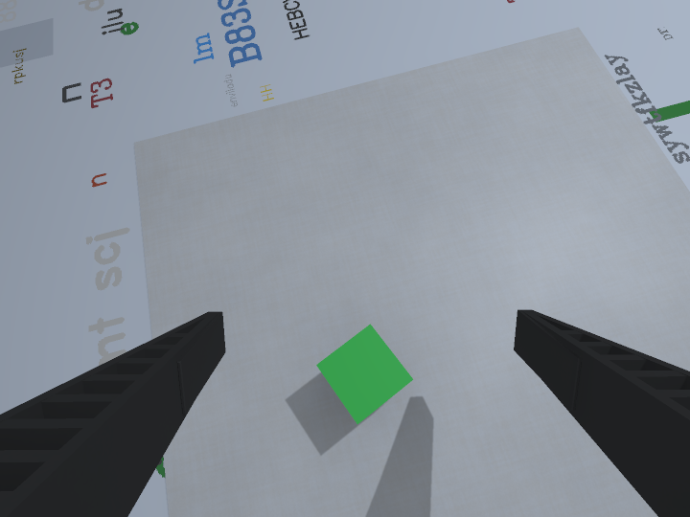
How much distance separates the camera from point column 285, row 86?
27.1 centimeters

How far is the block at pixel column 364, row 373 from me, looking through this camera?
17.2 centimeters

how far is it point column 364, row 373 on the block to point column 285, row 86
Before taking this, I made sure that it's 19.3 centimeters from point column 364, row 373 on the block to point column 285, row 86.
19.3 centimeters

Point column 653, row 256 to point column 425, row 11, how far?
21.1 centimeters

